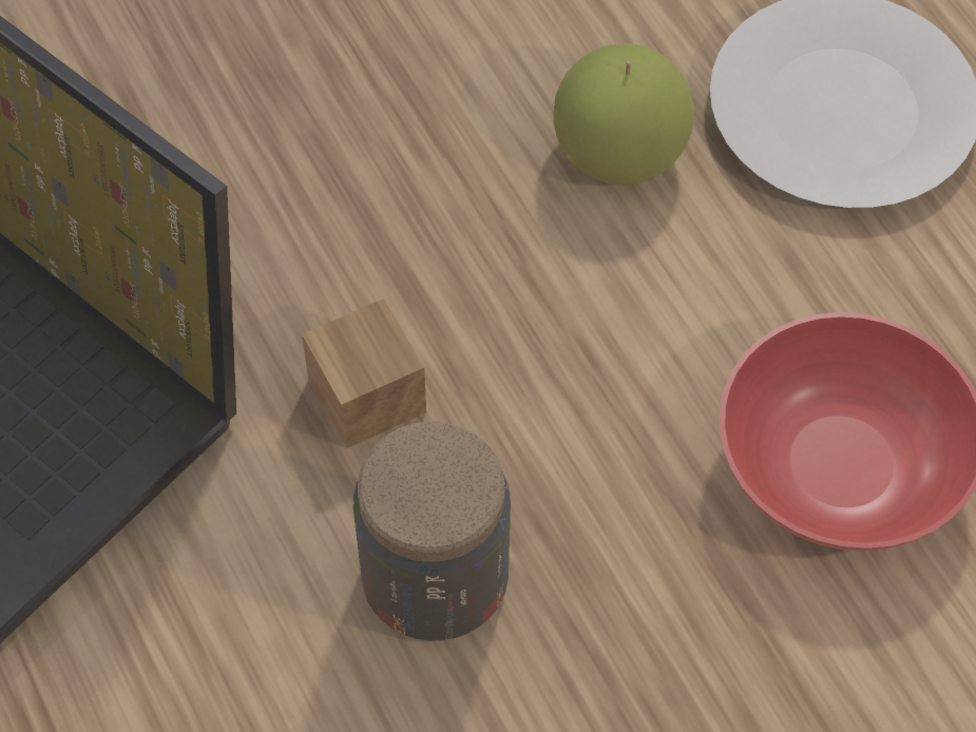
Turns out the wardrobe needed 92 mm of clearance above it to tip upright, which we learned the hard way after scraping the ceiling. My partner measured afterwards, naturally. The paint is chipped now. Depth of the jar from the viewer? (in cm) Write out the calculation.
Actual size ~ 7.6 cm
Edge pixels: (356, 531), (509, 531)
Size in the image = 509 - 356 = 153 px
Focal length ~ 2050 px
Distance = focal length * actual size / size in the image = 2050 * 7.6 / 153 = 101.8 cm
